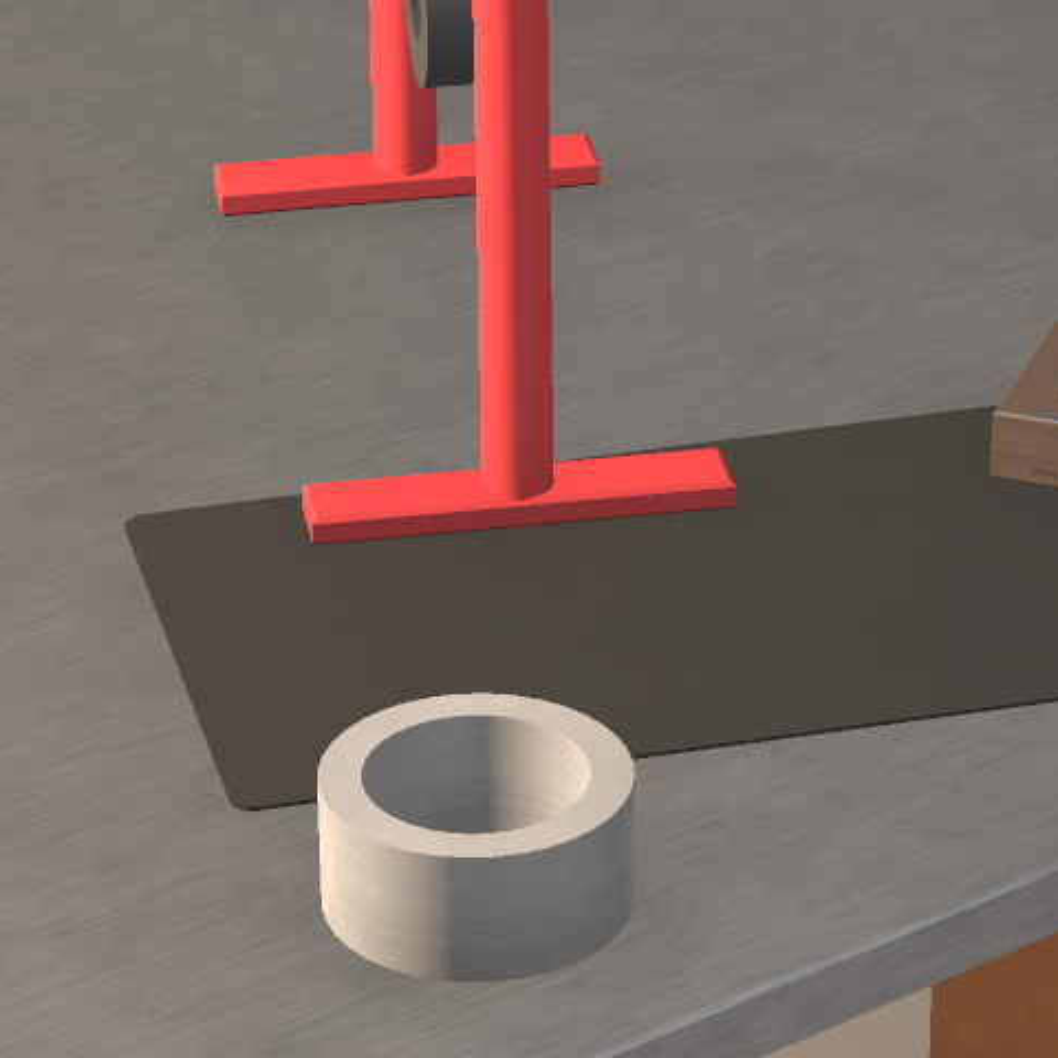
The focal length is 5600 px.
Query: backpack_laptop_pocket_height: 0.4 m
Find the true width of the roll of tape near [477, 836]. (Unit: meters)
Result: ~0.1 m.
